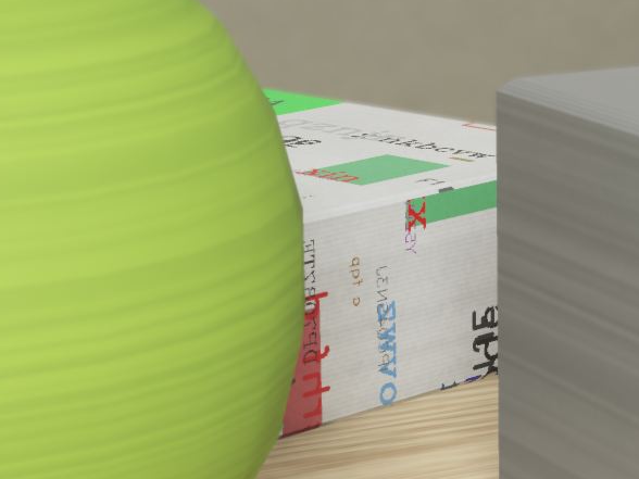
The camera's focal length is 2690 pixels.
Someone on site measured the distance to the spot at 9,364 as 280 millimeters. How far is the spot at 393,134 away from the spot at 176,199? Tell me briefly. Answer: It comes to 191 millimeters.
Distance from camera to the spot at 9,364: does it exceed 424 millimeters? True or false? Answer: False.
